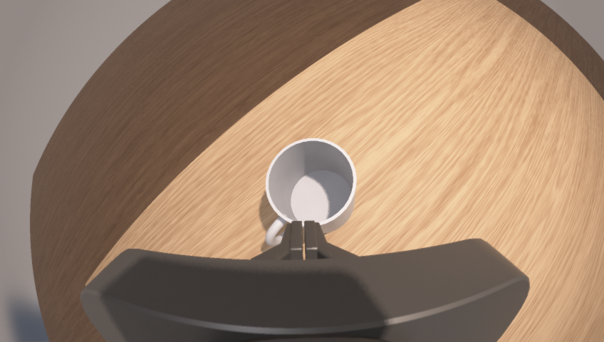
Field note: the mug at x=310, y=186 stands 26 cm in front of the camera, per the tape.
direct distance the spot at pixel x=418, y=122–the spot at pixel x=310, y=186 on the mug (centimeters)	16
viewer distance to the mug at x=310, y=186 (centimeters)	26
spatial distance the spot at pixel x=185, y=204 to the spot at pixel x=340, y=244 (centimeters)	22
